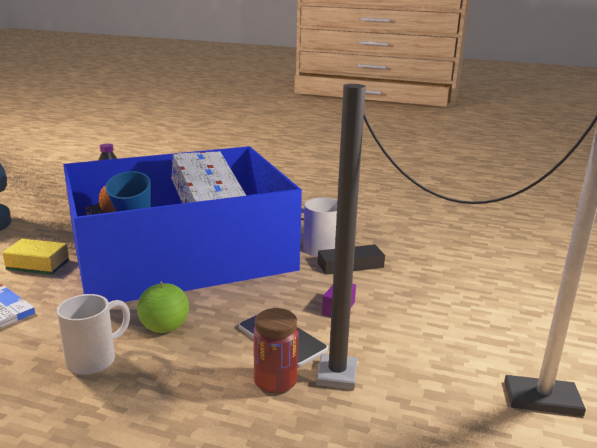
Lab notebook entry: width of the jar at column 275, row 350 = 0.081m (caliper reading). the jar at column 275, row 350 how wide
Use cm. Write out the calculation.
True size: about 8.1 cm (as stated)
Answer: 8.1 cm
